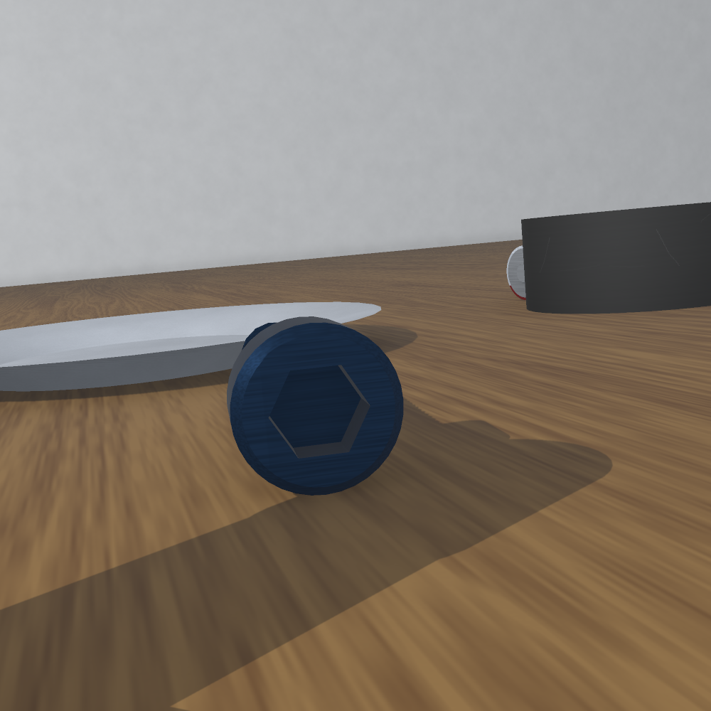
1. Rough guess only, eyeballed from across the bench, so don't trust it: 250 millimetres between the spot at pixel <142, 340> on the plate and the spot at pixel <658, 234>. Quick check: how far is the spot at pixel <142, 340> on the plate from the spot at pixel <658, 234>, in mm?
approx. 253 millimetres
